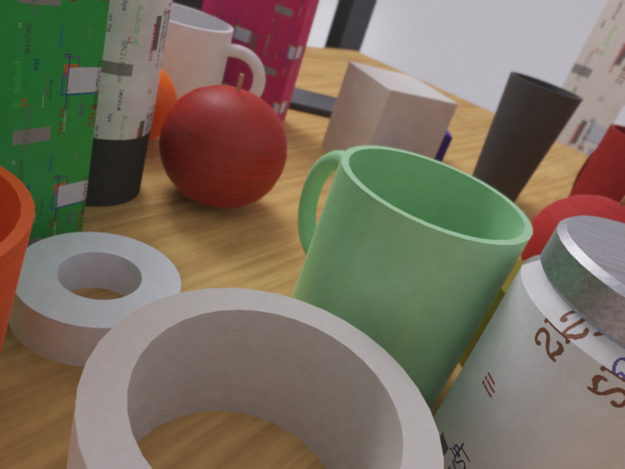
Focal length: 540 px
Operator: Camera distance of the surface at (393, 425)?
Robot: Looks like 0.158 meters.
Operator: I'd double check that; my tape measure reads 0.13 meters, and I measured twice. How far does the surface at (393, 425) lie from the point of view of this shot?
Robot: That's given as 0.13 meters.
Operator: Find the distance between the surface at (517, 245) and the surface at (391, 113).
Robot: Straight line: 0.207 meters.
